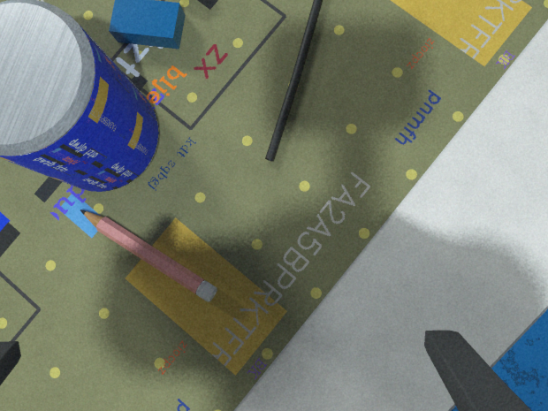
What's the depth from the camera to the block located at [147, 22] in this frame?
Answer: 33 centimeters.
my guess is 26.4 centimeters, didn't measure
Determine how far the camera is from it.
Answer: 33 centimeters.
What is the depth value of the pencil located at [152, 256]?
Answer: 31.7 centimeters.
